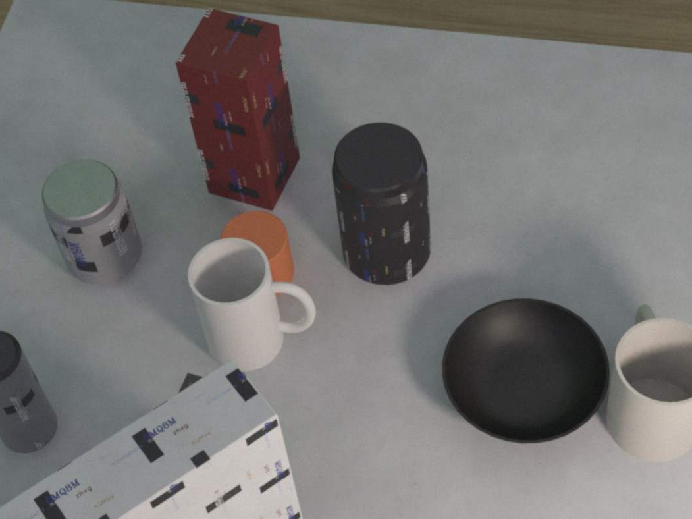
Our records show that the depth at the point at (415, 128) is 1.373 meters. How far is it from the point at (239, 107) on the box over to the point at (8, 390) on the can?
0.306 meters

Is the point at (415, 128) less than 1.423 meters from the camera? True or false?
True

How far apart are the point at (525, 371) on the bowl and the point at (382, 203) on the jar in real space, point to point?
0.192 meters

